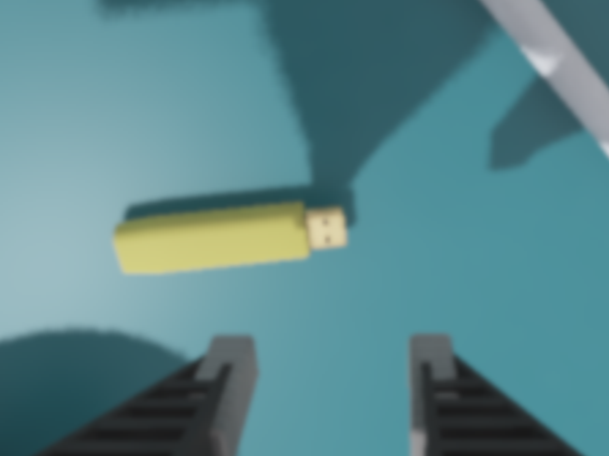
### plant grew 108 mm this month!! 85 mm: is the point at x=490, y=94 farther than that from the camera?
Yes

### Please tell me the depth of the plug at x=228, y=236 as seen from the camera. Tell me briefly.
About 111 mm from the camera.

